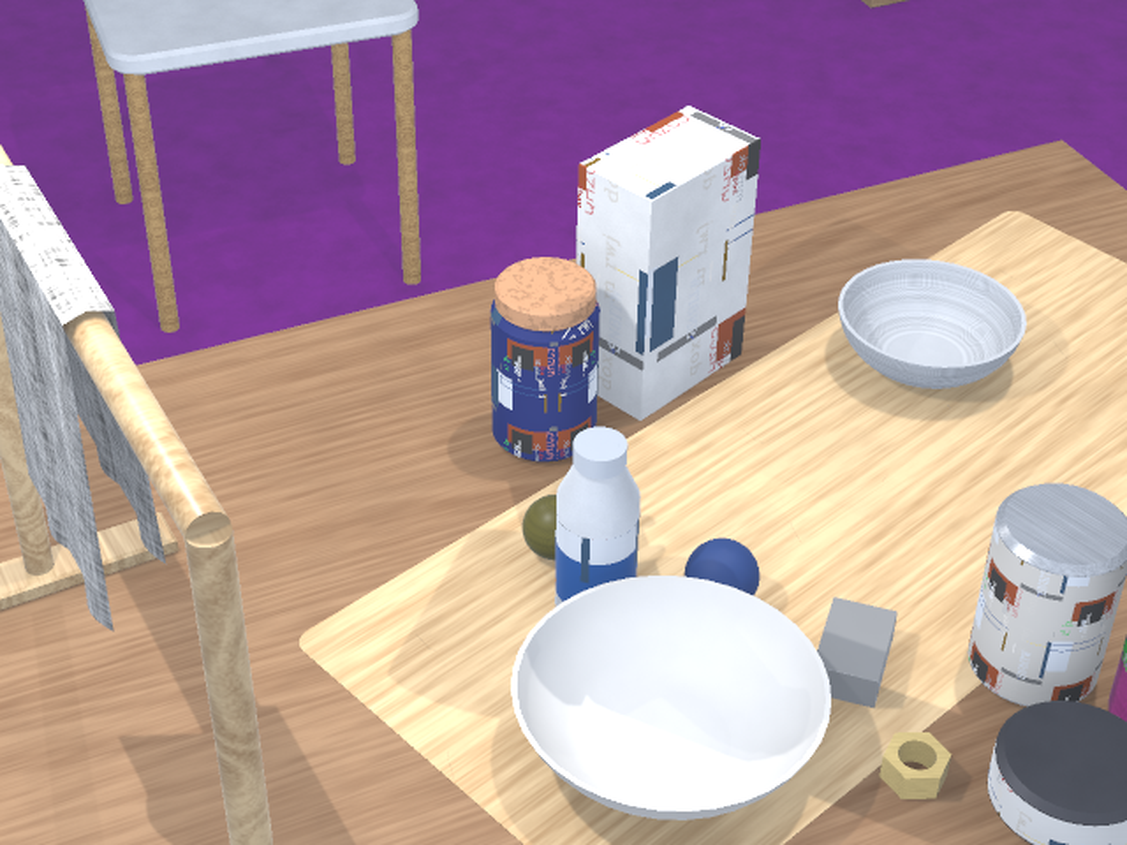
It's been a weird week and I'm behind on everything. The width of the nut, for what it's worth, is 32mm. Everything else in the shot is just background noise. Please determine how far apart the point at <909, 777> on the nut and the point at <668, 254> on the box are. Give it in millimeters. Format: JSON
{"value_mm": 342}
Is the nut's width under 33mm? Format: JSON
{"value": true}
